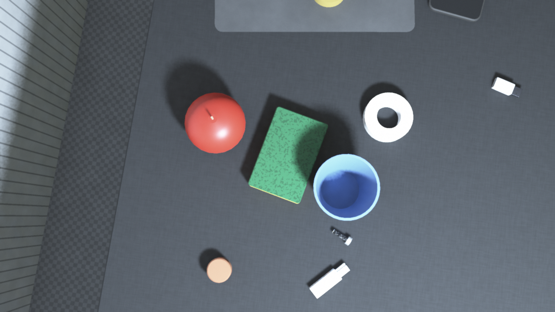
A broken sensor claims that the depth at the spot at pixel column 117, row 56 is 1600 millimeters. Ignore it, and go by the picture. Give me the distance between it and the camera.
The spot at pixel column 117, row 56 sits about 1508 millimeters away.
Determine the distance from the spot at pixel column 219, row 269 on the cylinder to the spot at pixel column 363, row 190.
Estimated: 210 millimeters.
